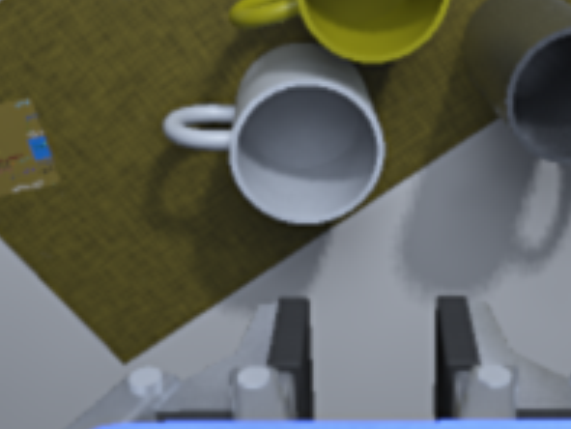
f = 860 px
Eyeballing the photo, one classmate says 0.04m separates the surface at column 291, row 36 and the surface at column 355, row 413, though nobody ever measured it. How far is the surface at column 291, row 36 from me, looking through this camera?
roughly 0.487m
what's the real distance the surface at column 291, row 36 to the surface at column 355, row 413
roughly 0.265m
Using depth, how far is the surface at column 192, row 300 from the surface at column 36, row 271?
roughly 0.097m
